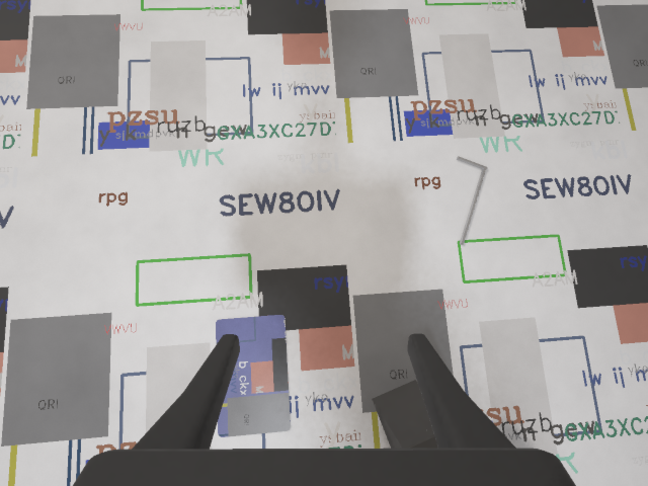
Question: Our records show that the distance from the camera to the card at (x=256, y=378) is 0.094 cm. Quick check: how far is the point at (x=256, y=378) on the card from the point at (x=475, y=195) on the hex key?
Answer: approximately 23.4 cm

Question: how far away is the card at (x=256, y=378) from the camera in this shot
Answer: It looks closer to 25.4 cm, so I'd double-check that 0.094 cm.

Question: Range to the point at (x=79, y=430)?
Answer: approximately 24.3 cm

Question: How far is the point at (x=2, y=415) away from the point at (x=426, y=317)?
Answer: approximately 32.6 cm

